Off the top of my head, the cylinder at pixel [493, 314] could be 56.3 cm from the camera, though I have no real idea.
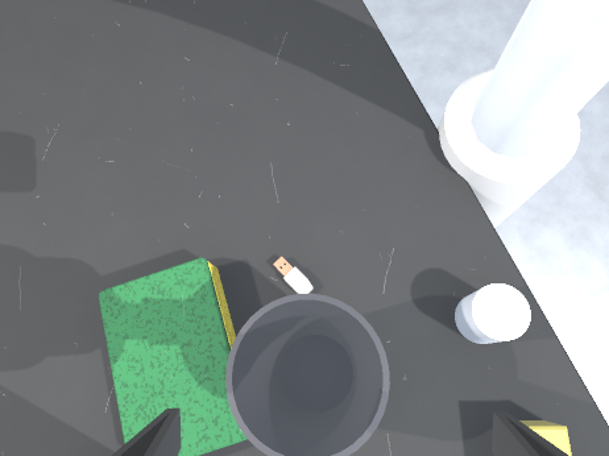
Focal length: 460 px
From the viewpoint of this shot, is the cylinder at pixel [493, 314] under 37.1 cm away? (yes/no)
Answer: Yes
